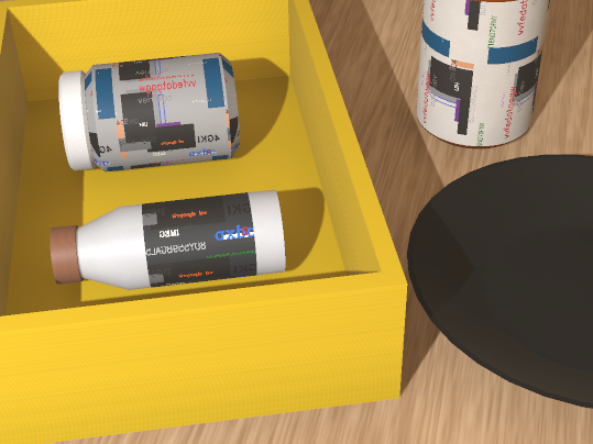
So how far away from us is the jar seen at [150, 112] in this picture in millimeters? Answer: 578
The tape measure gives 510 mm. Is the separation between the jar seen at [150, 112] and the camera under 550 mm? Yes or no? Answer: yes
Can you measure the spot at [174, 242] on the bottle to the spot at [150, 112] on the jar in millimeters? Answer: 89
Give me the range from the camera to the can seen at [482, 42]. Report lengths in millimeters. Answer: 514
